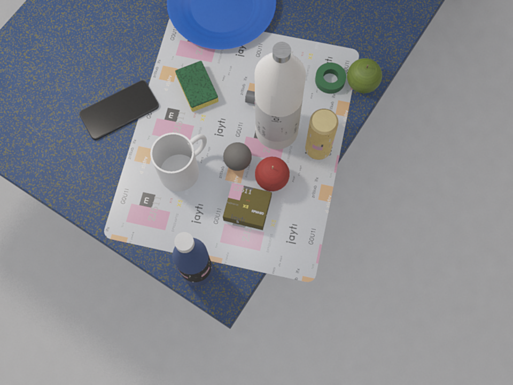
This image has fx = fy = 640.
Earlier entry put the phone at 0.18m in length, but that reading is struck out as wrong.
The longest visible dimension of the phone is 0.15m.
